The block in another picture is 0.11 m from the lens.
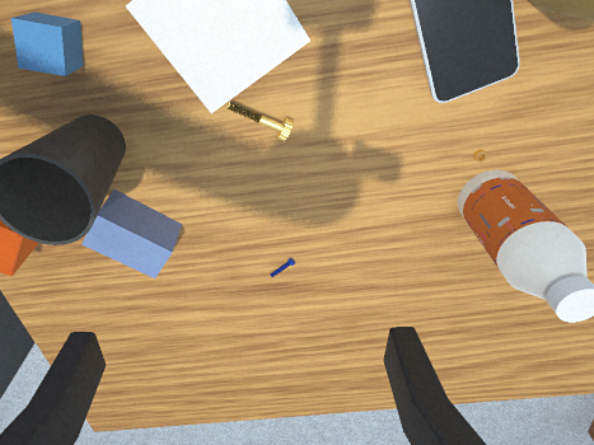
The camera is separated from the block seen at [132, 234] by 0.37 m.
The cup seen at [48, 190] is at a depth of 0.331 m.
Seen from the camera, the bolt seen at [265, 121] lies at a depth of 0.354 m.
